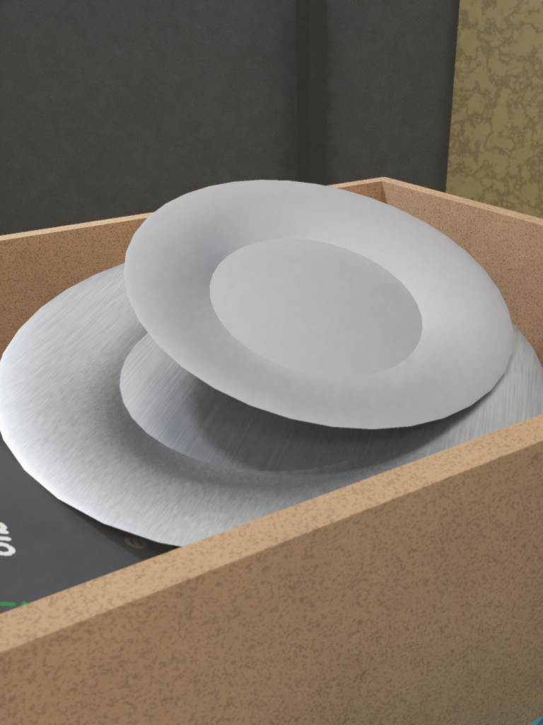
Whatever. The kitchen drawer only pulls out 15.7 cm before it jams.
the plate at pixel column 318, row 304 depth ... 34.3 cm
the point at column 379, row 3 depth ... 257.4 cm
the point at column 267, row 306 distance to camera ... 33.5 cm
